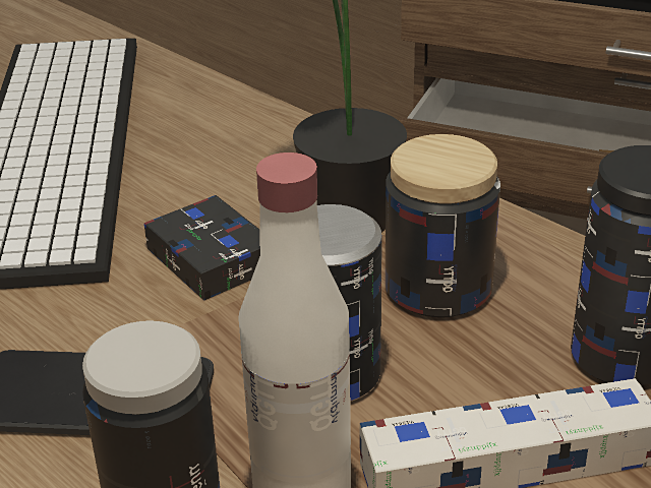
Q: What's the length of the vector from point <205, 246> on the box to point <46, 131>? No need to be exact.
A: 10 inches.
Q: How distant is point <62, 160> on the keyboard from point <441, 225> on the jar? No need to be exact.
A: 15 inches.
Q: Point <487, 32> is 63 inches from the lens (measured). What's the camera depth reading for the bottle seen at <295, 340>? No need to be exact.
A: 23 inches.
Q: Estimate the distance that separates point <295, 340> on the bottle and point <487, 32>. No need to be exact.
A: 44 inches.
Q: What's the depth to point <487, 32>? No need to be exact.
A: 63 inches.
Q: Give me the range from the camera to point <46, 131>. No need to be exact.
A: 41 inches.
